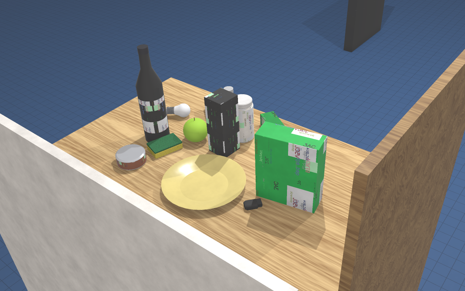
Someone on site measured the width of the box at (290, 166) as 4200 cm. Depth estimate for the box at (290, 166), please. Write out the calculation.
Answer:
4200 cm can't be right, so I'll go by the picture.
Physical size ≈ 16.9 cm
Edge pixels: (255, 159), (323, 175)
Size in pixels = √((323 - 255)² + (175 - 159)²) = 70 px
Focal length ≈ 470 px
Distance from the camera = focal length · physical size / size in pixels = 470 · 16.9 / 70 = 113.5 cm
